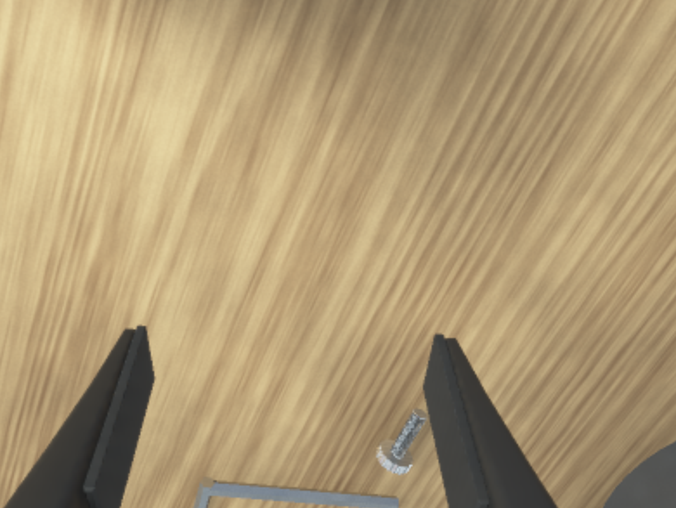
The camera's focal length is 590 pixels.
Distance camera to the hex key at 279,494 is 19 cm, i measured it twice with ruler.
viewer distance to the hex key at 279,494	19 cm
